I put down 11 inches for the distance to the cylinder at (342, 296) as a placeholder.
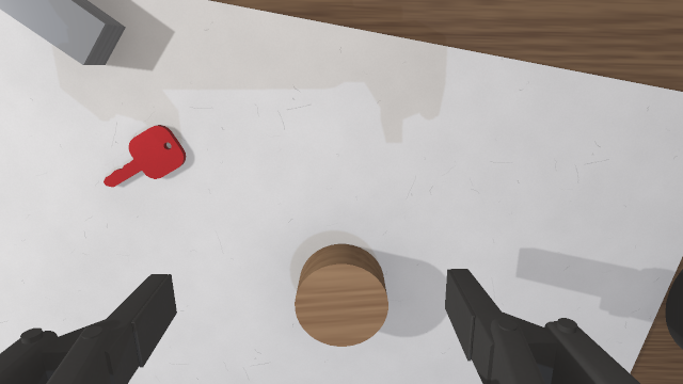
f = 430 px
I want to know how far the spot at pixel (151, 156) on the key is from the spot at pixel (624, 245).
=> about 10.6 inches
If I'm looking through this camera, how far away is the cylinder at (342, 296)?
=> about 9 inches
